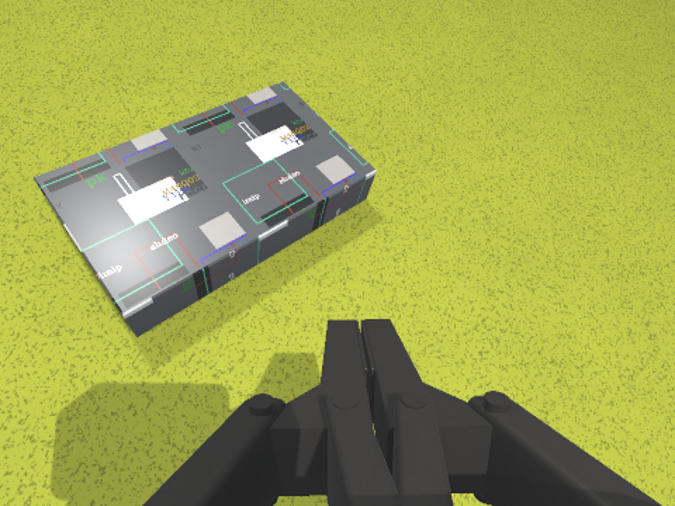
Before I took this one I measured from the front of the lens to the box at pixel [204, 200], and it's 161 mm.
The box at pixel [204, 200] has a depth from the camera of 161 mm.
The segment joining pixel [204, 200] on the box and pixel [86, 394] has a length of 79 mm.
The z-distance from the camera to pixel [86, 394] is 138 mm.
